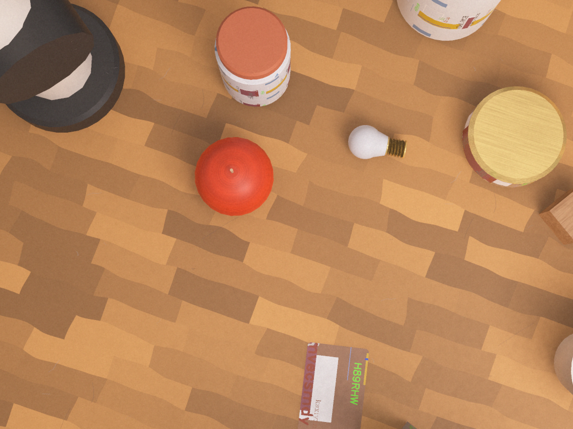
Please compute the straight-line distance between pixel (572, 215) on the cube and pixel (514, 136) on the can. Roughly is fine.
About 8 centimetres.
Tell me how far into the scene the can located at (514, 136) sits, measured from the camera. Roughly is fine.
About 78 centimetres.
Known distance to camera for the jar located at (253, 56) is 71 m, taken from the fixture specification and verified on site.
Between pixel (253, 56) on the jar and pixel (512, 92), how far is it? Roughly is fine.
About 23 centimetres.
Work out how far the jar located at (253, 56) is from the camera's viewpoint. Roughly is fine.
I think there's been a mix-up: it looks like 71 centimetres, not 71 m.
